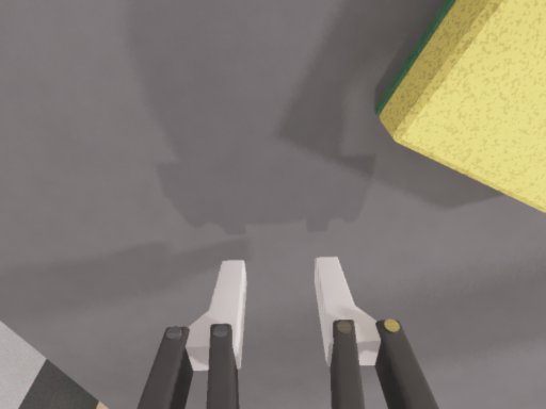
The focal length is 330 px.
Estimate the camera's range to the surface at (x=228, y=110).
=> Approximately 0.125 meters.
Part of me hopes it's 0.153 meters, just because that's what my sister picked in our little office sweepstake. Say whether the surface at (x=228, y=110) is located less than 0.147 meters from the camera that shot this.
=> Yes.
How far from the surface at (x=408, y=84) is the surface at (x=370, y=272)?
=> Approximately 0.103 meters.
